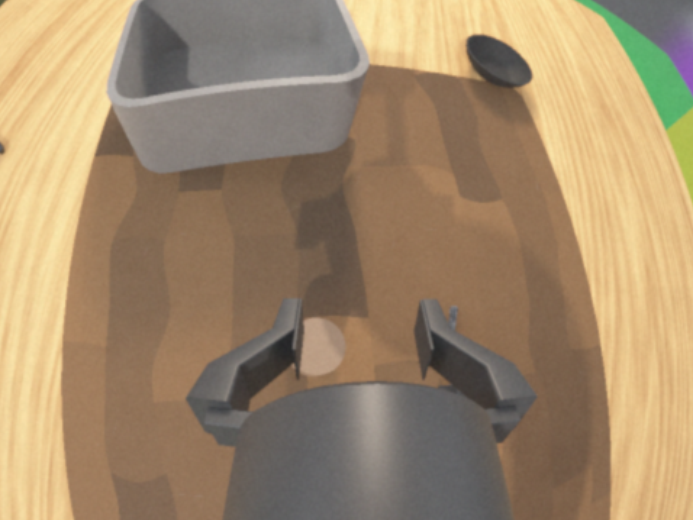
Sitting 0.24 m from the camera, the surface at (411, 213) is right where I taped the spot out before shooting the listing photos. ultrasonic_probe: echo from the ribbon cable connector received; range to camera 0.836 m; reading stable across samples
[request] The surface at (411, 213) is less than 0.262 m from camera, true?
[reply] yep
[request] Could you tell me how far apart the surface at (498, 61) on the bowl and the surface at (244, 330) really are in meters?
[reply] 0.357 m
